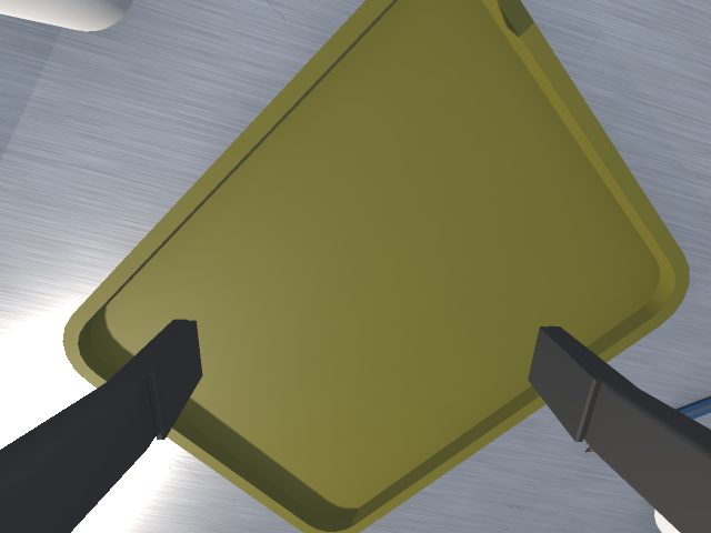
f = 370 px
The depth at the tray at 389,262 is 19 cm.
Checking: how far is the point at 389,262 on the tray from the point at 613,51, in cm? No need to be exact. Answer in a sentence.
It comes to 14 cm.

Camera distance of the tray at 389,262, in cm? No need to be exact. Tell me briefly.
From what you told me, 19 cm.

